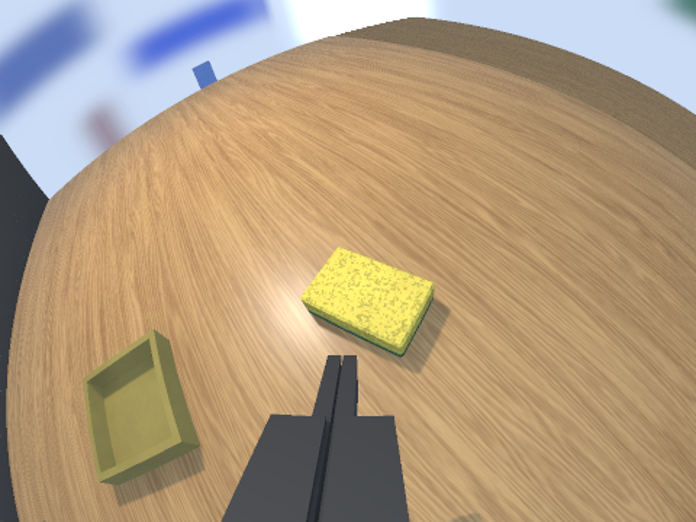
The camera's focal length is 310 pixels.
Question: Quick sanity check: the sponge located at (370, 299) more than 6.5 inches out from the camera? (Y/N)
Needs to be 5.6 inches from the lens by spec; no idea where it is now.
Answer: Y

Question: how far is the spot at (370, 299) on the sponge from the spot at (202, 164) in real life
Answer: 16.4 inches

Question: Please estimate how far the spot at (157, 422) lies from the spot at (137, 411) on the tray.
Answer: 1.3 inches

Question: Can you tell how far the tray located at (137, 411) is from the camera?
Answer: 9.1 inches

